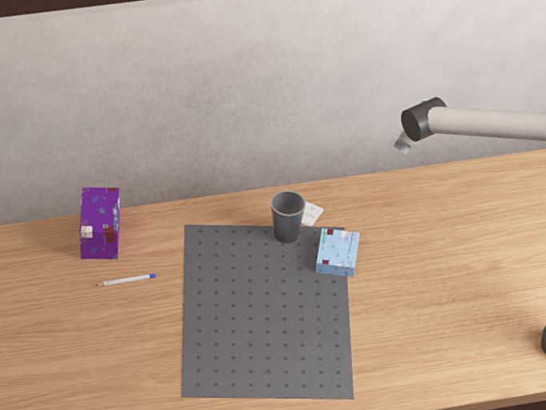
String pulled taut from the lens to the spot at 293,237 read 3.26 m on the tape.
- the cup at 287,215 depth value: 3.21 m
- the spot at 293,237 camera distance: 3.26 m
